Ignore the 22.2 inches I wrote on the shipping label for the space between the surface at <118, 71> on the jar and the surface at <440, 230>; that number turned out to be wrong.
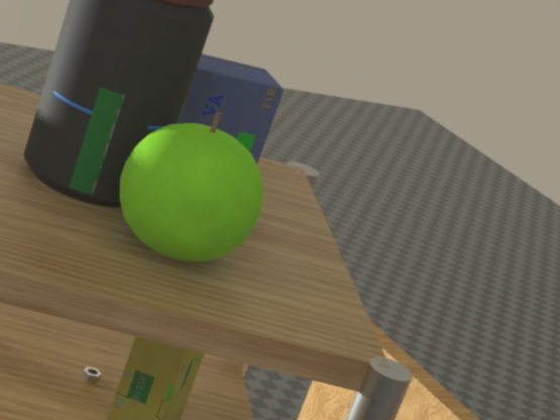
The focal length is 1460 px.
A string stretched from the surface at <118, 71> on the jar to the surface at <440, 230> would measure 187 inches.
